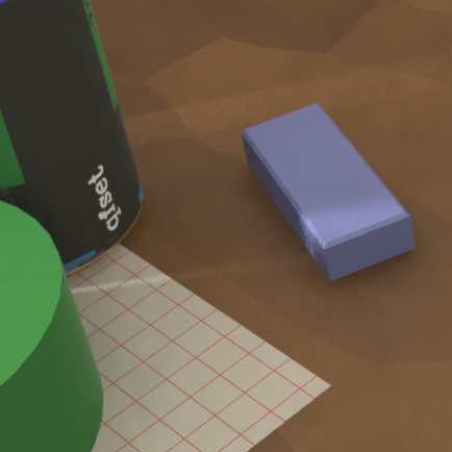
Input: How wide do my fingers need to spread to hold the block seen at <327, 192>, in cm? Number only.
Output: 3.1
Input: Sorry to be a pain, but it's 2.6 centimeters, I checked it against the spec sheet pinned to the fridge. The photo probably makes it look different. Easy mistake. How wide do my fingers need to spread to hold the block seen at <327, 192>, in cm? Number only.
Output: 2.6
